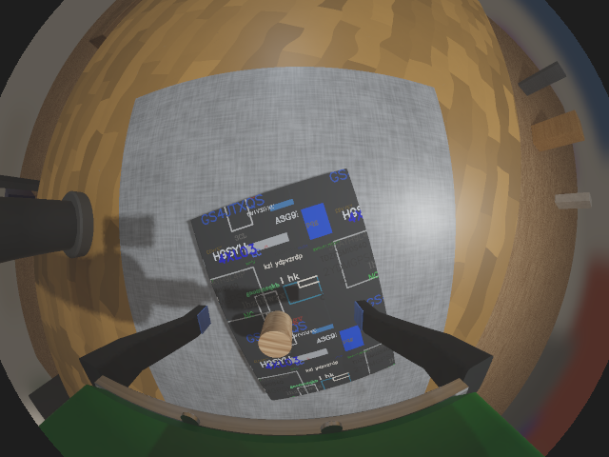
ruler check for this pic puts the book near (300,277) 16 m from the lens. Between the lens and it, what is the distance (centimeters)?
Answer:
Roughly 16 cm. The 16 m figure must have the wrong number or unit.
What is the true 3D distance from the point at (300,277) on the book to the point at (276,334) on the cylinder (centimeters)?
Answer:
5 cm
